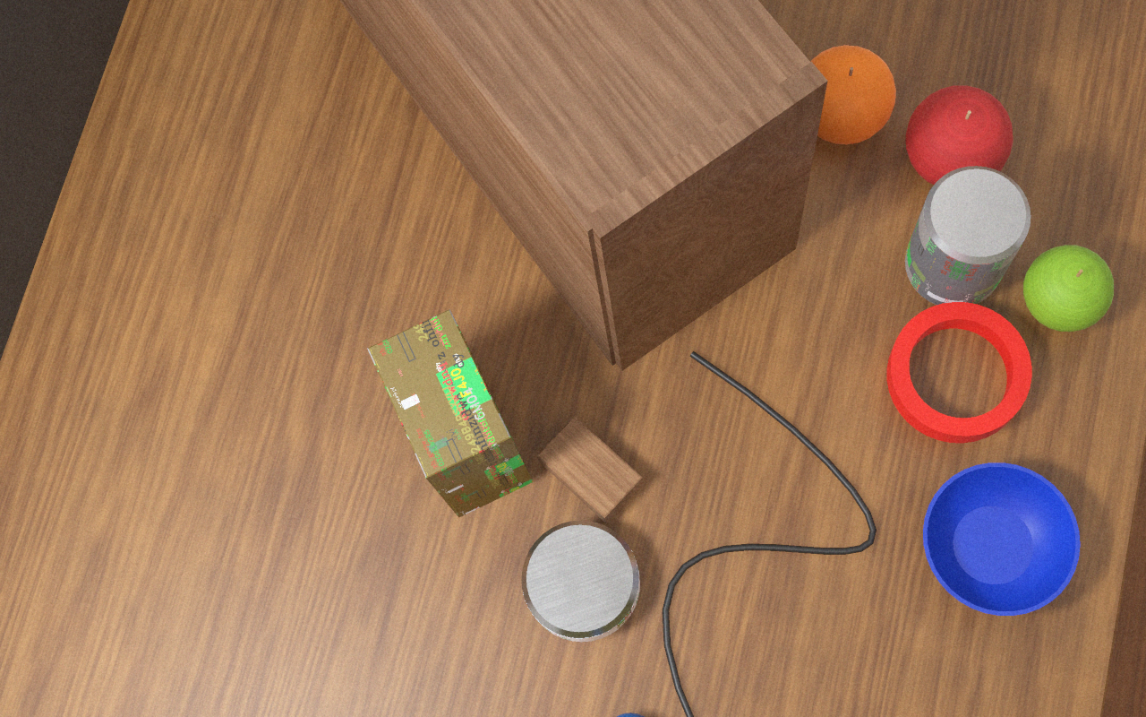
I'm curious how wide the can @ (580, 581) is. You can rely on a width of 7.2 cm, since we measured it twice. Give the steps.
Real size: about 7.2 cm (given)
So the width is 7.2 cm.
